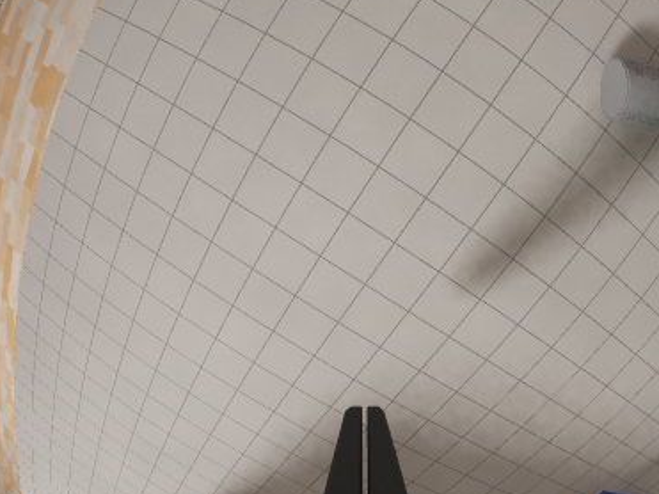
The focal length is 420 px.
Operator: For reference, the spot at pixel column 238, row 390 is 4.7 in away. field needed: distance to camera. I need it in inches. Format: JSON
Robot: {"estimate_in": 4.7}
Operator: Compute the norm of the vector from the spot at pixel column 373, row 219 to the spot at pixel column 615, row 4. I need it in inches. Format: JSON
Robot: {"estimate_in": 3.1}
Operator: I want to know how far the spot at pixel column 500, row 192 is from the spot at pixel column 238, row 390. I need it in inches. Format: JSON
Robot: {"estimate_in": 3.6}
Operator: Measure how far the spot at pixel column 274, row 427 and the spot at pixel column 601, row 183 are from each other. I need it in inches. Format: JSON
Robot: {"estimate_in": 4.5}
